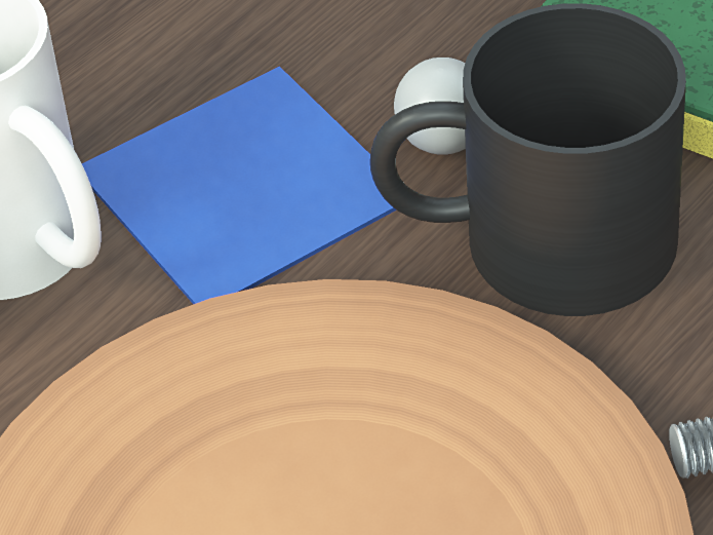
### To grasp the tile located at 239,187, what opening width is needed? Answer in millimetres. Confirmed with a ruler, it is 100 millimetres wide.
100 millimetres

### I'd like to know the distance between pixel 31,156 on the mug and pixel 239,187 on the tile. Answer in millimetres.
105 millimetres

